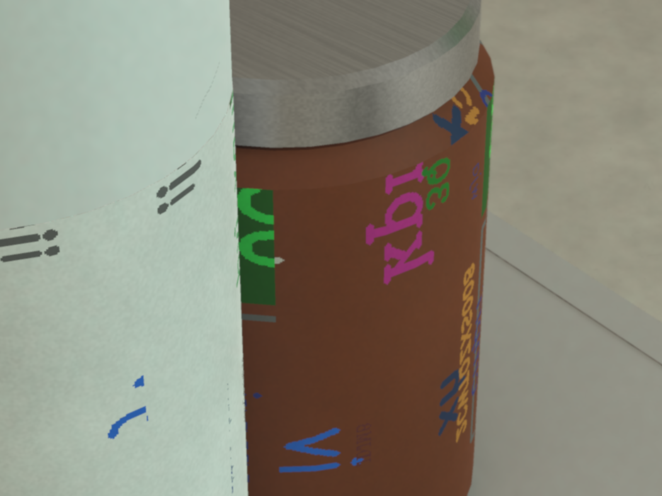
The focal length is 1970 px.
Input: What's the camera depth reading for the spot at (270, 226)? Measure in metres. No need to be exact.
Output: 0.36 meters
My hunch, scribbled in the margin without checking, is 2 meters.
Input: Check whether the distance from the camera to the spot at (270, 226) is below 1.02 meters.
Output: yes
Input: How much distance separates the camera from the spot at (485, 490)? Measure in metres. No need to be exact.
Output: 0.45 meters
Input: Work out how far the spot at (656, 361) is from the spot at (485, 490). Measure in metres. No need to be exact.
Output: 0.06 meters
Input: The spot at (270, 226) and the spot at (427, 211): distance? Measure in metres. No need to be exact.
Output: 0.03 meters
